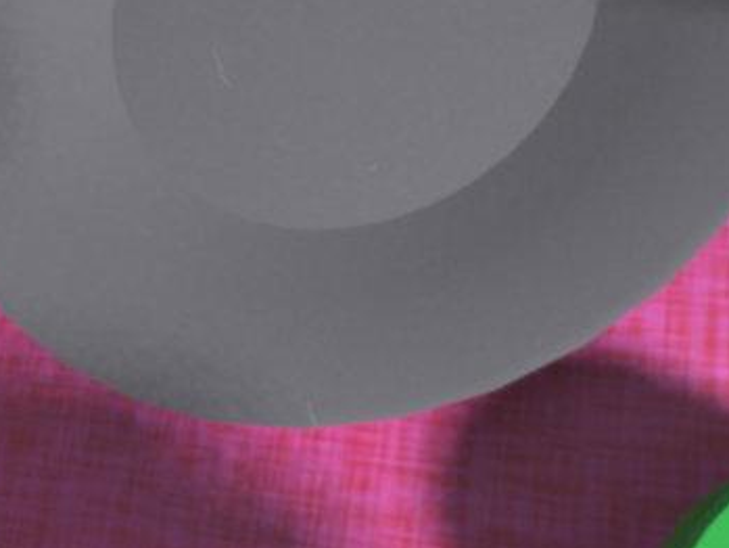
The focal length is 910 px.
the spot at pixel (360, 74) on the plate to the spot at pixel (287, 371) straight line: 6.9 centimeters
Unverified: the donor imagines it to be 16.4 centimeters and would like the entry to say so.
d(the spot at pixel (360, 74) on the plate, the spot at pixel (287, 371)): 6.9 centimeters
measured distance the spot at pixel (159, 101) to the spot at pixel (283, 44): 3.1 centimeters
